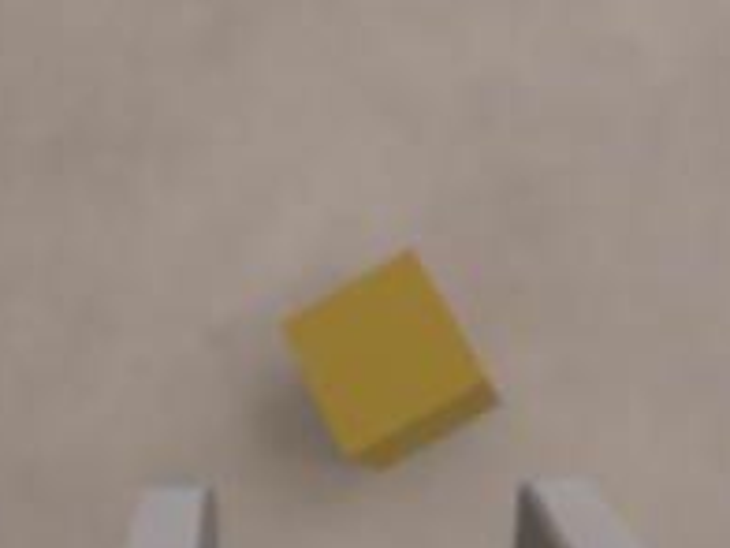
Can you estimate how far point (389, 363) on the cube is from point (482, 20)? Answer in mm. 105 mm
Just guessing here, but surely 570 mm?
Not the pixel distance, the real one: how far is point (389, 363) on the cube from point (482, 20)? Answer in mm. 105 mm
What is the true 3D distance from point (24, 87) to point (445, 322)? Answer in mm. 159 mm
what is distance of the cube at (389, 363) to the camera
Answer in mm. 224 mm
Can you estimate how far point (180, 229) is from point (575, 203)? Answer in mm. 103 mm
